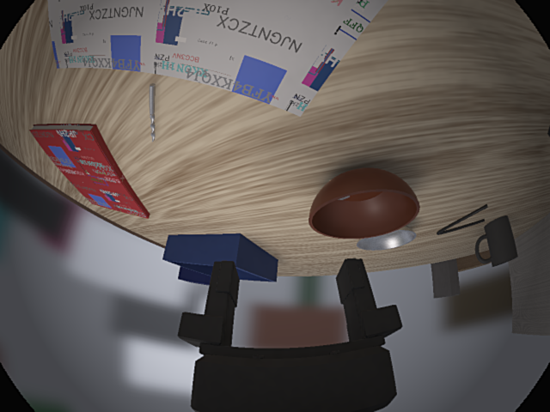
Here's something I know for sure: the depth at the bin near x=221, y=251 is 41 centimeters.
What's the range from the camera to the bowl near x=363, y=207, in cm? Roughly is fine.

Along the camera's viewing axis, the bowl near x=363, y=207 is 25 centimeters out.

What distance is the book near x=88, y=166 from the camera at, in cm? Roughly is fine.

The z-distance from the camera to the book near x=88, y=166 is 20 centimeters.

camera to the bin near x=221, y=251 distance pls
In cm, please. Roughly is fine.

The camera sees the bin near x=221, y=251 at a depth of 41 centimeters.

